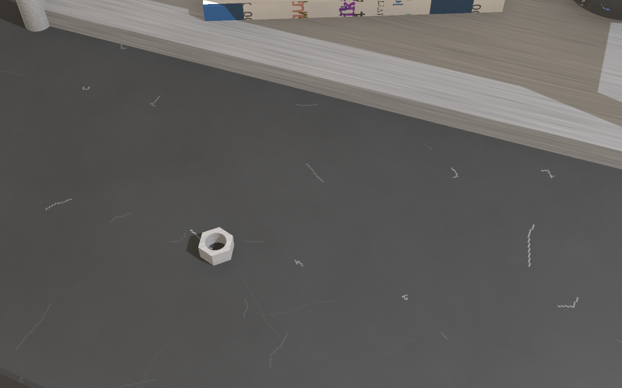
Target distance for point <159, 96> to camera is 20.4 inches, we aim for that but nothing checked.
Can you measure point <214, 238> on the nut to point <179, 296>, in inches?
About 1.4 inches
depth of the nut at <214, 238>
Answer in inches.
About 15.4 inches
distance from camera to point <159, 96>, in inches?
About 18.2 inches
